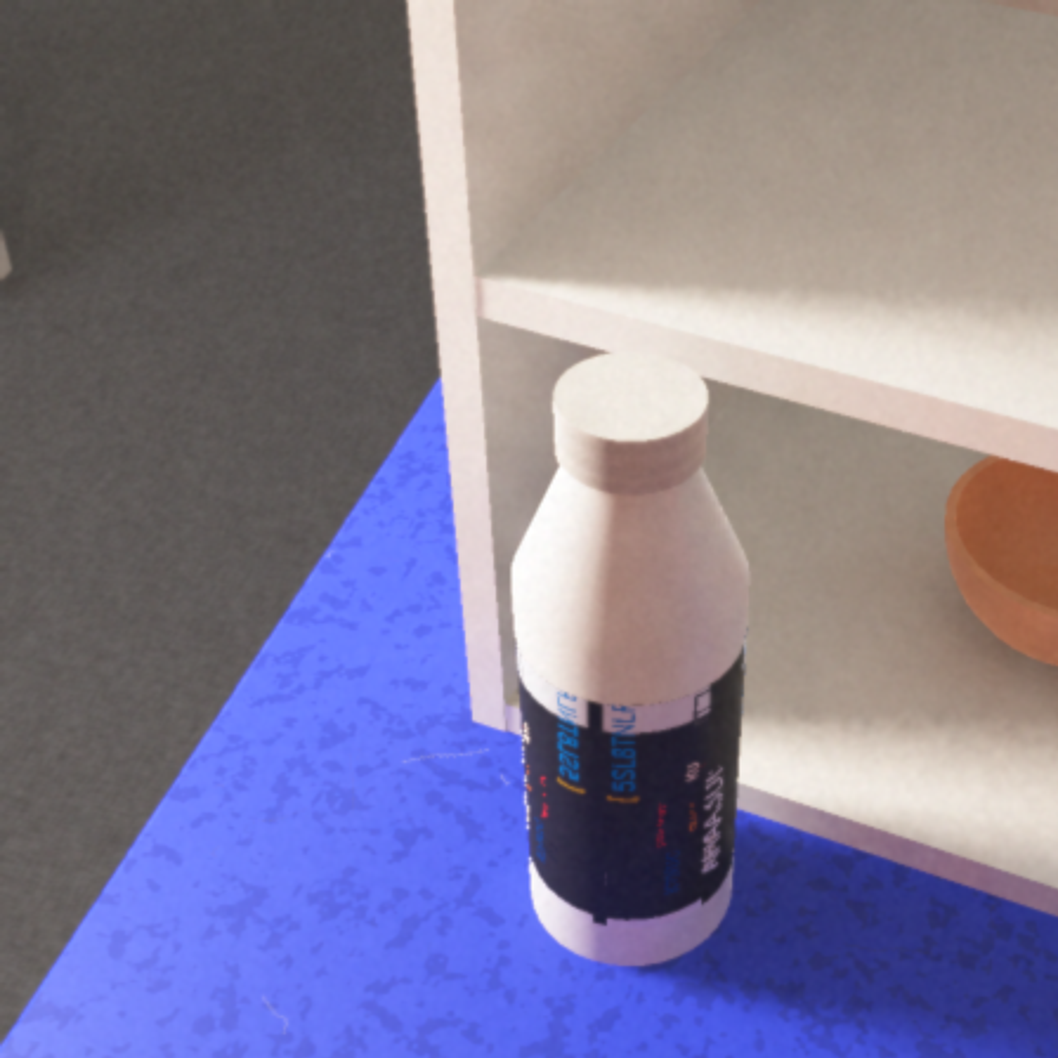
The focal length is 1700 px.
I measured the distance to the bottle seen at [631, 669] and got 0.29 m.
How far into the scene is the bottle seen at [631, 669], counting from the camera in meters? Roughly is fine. 0.29 m.
